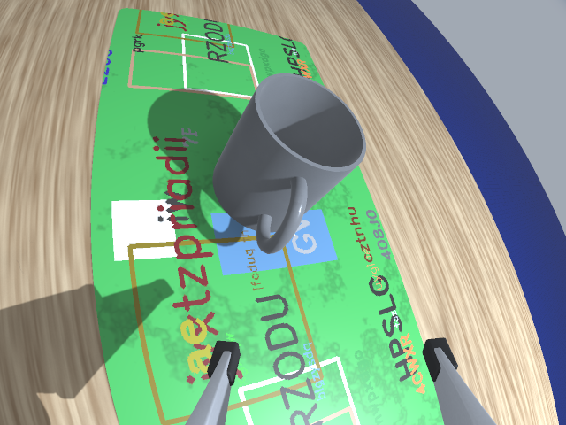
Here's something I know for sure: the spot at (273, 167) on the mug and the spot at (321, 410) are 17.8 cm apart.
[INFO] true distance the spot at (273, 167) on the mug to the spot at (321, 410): 17.8 cm
